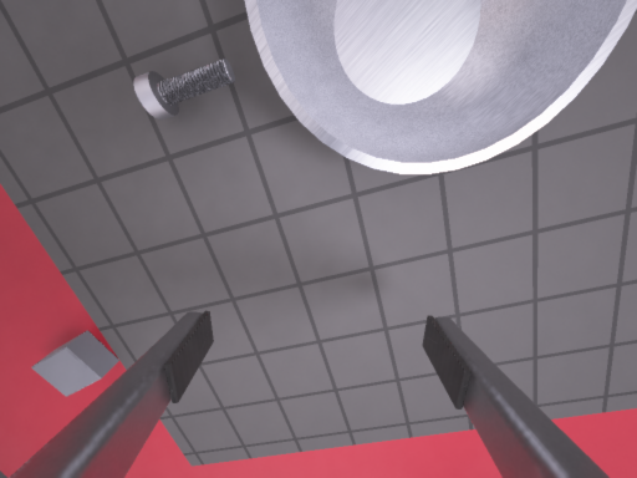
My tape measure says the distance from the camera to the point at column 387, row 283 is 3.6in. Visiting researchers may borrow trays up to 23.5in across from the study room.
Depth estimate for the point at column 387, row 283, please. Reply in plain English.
3.6in.
